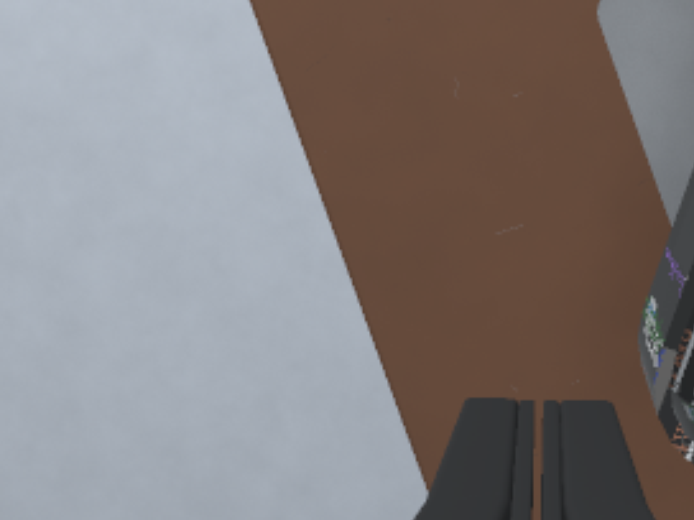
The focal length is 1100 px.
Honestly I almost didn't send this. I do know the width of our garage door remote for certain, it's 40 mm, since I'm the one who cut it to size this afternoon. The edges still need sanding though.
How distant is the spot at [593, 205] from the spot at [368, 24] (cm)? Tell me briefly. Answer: About 11 centimetres.
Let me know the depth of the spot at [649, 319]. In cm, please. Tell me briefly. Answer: Maybe 40.3 centimetres.
